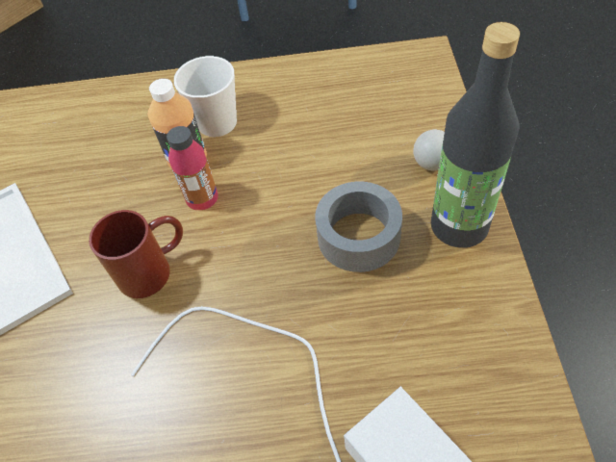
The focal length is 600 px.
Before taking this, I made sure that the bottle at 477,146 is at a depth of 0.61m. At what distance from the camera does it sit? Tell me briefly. Depth: 0.61m.
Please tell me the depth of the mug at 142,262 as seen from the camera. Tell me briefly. 0.706m.
